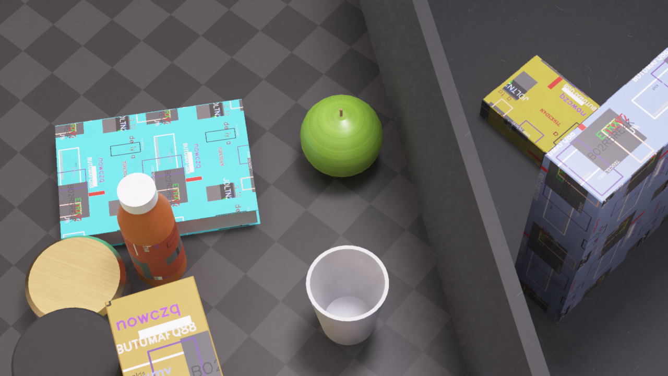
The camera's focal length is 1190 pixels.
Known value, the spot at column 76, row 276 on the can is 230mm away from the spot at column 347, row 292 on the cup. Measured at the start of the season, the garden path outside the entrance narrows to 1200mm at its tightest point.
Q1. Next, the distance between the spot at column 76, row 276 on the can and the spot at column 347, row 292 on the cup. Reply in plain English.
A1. Going straight from the spot at column 76, row 276 on the can to the spot at column 347, row 292 on the cup covers 230mm.

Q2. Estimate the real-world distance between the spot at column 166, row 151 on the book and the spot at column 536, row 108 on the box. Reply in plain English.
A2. In the real scene, the spot at column 166, row 151 on the book and the spot at column 536, row 108 on the box are separated by 338mm, point to point.

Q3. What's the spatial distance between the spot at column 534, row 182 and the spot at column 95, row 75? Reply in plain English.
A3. The segment joining the spot at column 534, row 182 and the spot at column 95, row 75 has a length of 429mm.

